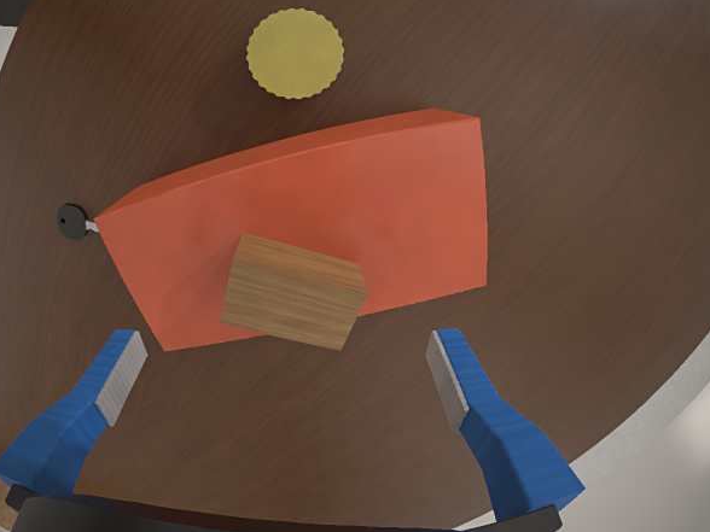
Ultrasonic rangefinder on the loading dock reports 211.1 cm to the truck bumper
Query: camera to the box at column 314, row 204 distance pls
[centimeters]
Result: 12.4 cm
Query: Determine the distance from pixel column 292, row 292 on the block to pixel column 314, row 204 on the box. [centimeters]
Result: 3.3 cm
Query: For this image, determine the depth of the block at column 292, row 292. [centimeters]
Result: 11.5 cm
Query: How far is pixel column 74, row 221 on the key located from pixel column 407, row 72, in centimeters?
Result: 20.5 cm
